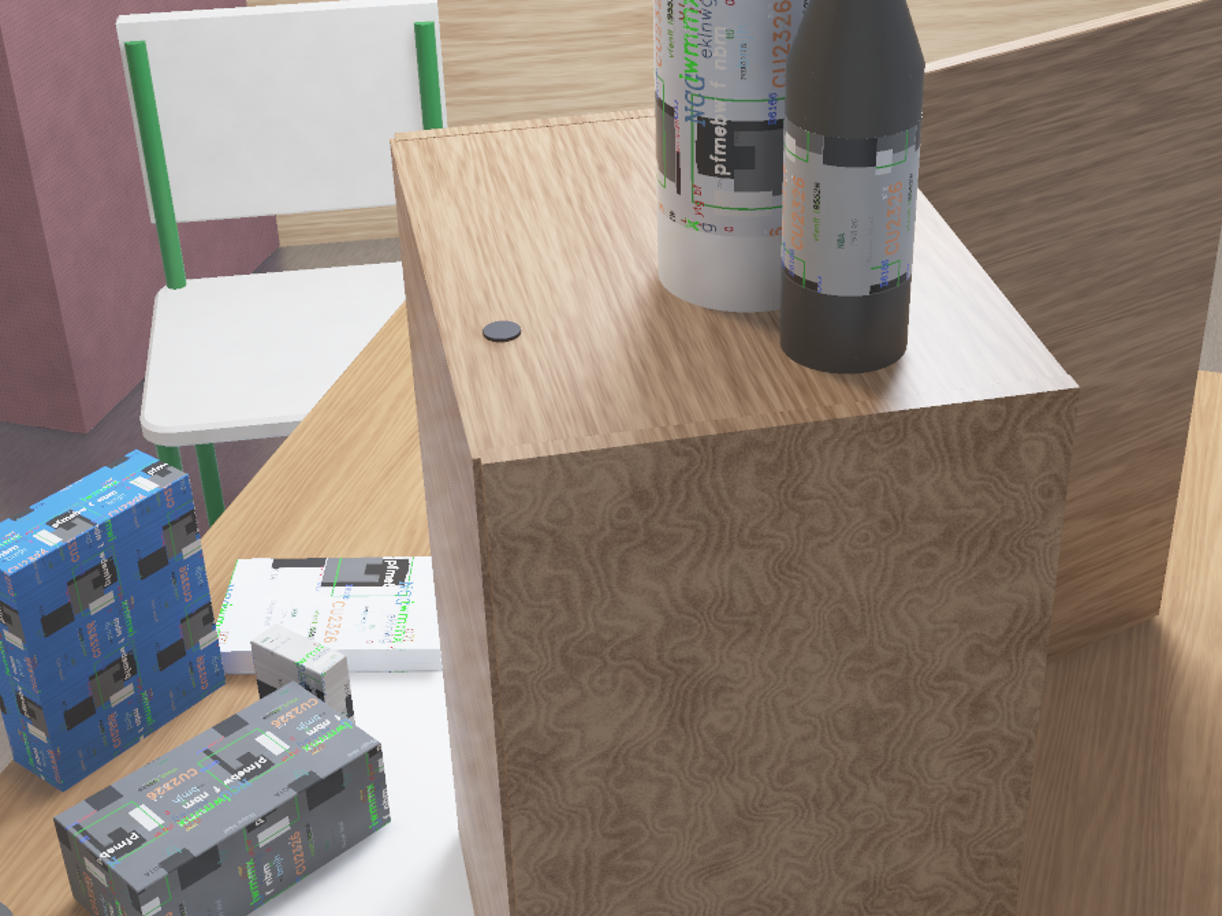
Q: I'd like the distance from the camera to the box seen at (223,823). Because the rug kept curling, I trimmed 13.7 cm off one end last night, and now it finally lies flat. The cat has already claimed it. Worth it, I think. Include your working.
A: Real span ≈ 22.4 cm
Opposite edges: (85, 908), (362, 728)
Span in the image = √((362 - 85)² + (908 - 728)²) = 330 px
Focal length ≈ 1910 px
Depth = focal length · real span / span in the image = 1910 · 22.4 / 330 = 129.6 cm
